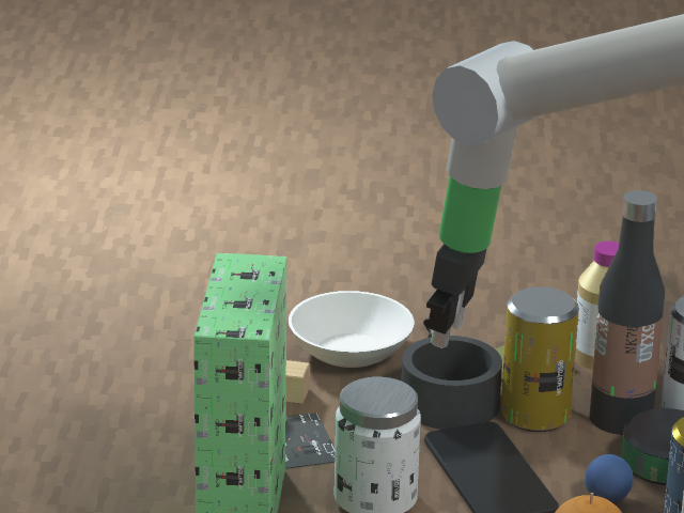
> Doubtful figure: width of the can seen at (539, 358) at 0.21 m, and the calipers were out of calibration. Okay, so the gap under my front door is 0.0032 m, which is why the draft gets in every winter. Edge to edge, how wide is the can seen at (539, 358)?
0.06 m
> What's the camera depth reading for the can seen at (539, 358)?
2.11 m
